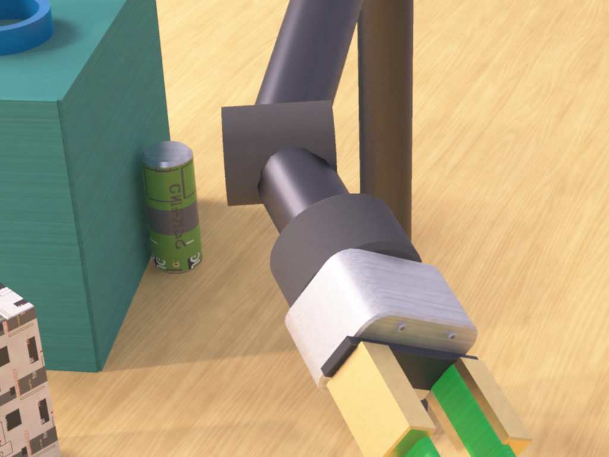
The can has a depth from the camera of 1.38 m.
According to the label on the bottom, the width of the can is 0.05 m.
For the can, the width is 0.05 m.
